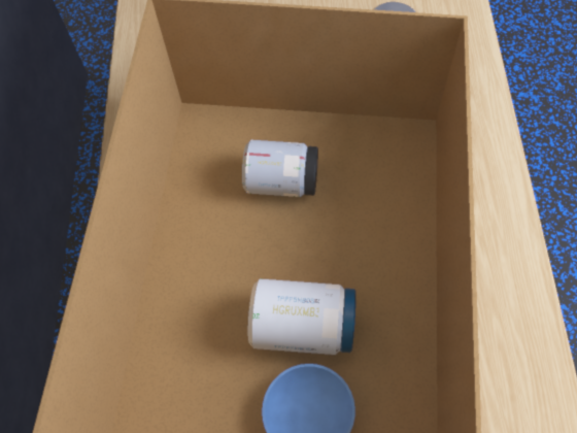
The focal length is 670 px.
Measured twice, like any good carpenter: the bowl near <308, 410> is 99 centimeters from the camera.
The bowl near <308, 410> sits 99 centimeters from the camera.
